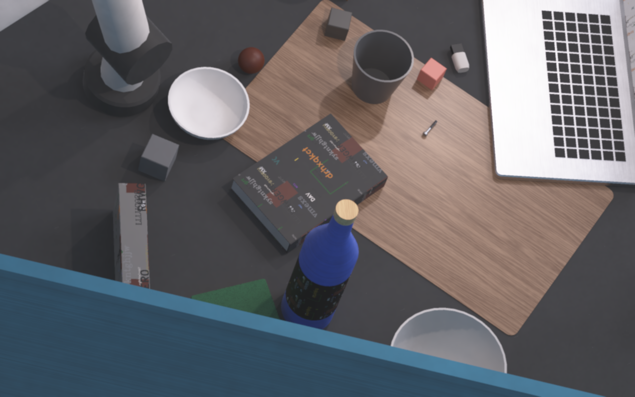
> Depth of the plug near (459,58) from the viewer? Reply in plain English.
Seen from the camera, the plug near (459,58) lies at a depth of 11 feet.
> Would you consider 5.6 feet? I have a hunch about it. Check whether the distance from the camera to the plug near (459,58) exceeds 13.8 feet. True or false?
false
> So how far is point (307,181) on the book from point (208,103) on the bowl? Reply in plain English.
Straight-line distance, point (307,181) on the book to point (208,103) on the bowl: 0.7 feet.
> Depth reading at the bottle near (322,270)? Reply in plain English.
The distance between the lens and the bottle near (322,270) is 9.6 feet.
